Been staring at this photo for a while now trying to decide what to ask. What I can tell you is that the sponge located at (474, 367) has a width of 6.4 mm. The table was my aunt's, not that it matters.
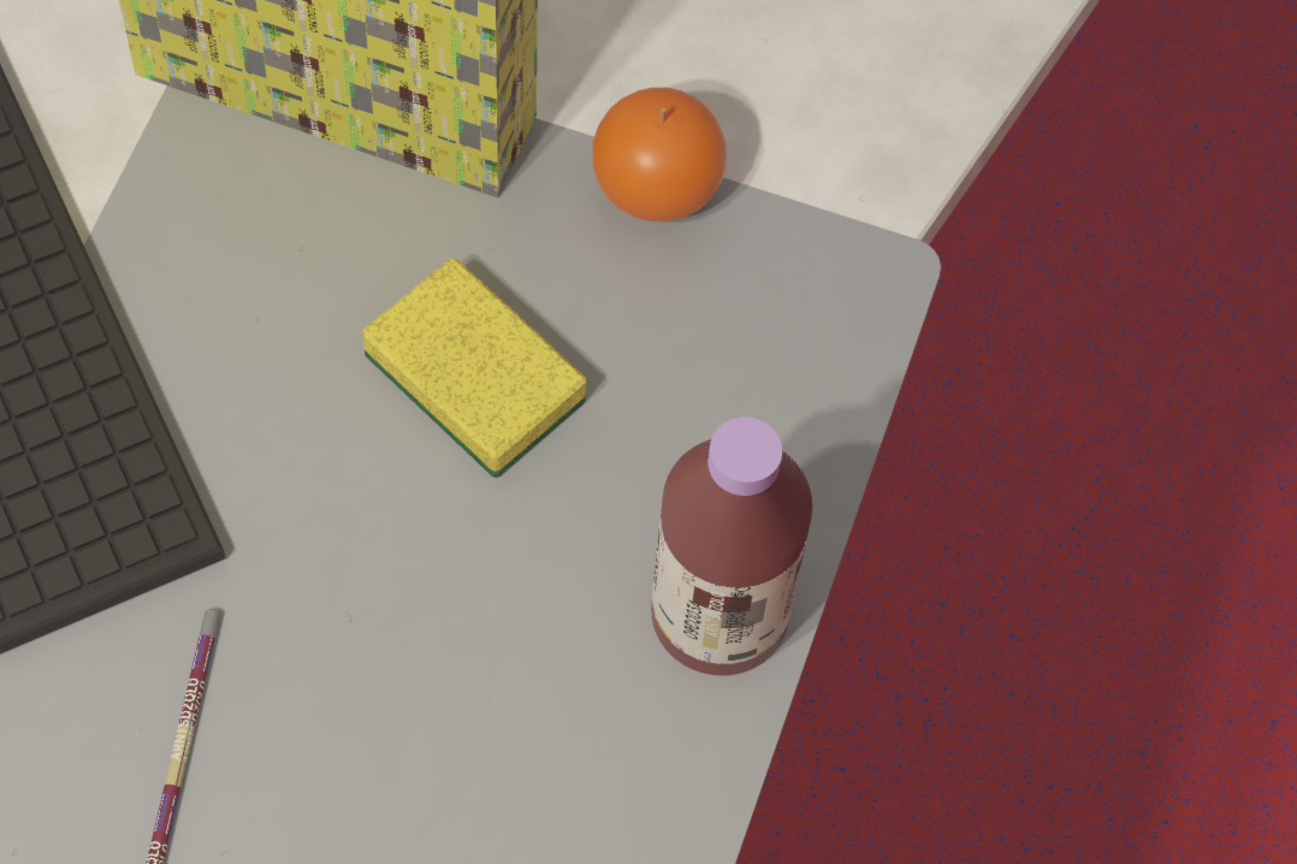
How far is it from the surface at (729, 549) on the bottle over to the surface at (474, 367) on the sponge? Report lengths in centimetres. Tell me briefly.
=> Just about 20.8 cm.
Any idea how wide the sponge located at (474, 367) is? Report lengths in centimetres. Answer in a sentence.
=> Roughly 6.4 cm. The 6.4 mm figure must have the wrong number or unit.
